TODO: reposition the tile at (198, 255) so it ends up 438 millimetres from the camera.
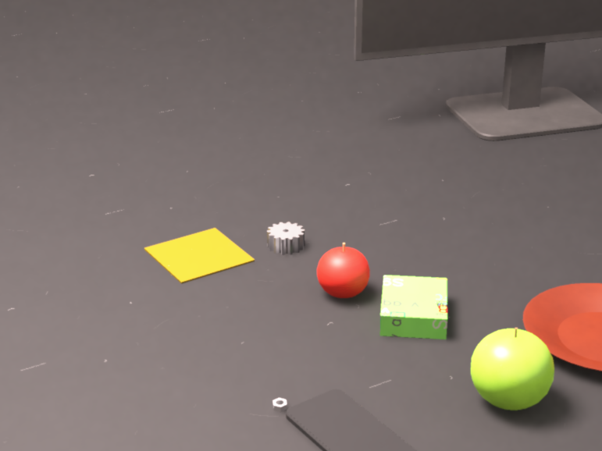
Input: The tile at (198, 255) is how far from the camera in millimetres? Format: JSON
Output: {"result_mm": 1420}
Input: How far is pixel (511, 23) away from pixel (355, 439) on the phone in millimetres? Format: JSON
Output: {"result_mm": 880}
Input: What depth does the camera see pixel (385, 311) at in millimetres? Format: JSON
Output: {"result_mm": 1254}
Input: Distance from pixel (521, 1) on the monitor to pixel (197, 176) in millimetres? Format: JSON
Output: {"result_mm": 562}
